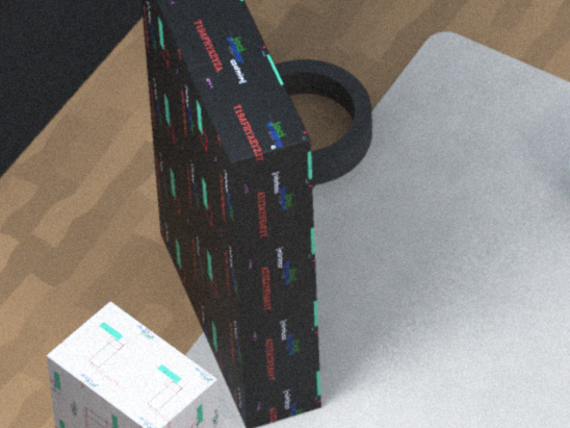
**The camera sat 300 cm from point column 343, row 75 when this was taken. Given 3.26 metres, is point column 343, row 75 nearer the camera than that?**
Yes.

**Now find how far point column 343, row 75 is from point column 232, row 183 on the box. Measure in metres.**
0.36

